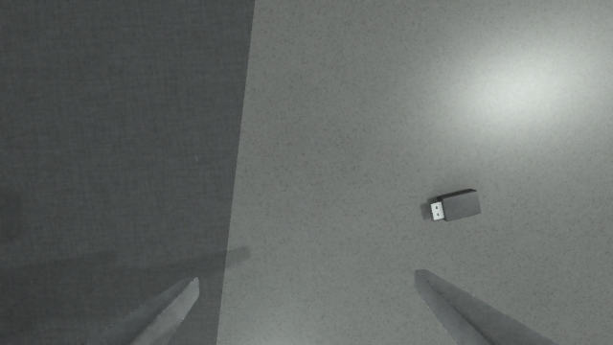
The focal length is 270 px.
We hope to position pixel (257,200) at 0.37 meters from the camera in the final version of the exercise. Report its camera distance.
0.23 meters.
